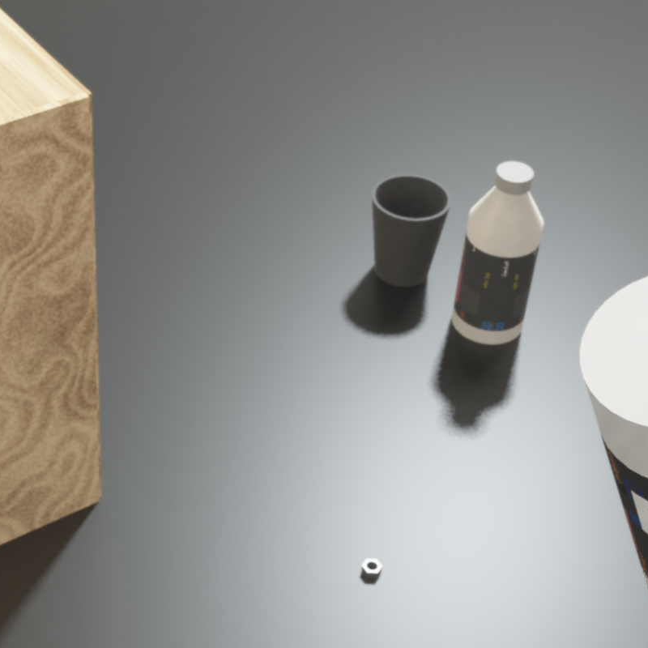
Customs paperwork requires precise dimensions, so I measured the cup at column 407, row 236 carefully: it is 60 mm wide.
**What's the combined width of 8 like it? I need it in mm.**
480 mm

